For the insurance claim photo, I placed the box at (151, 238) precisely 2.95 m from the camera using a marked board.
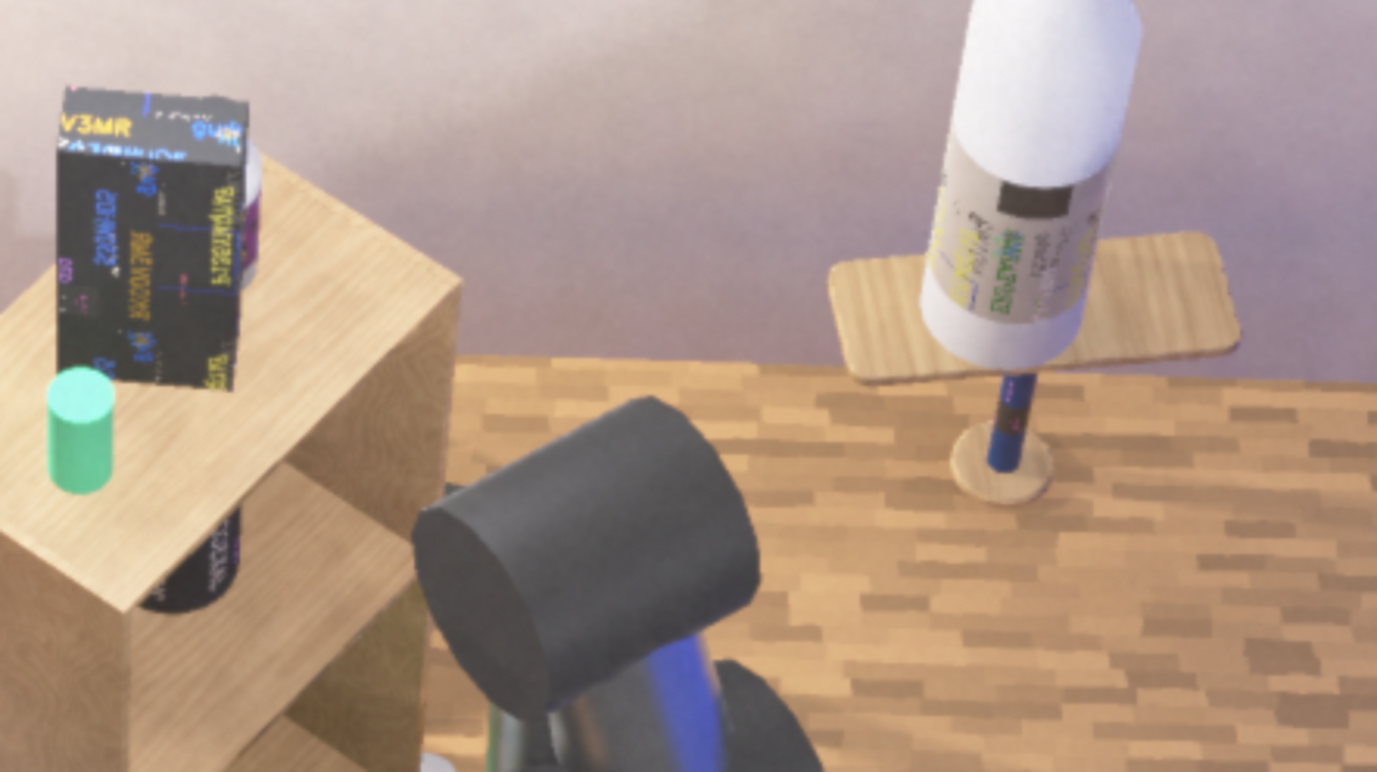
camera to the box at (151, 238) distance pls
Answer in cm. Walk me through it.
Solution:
Distance ≈ 295.0 cm (given)
Answer: 295.0 cm
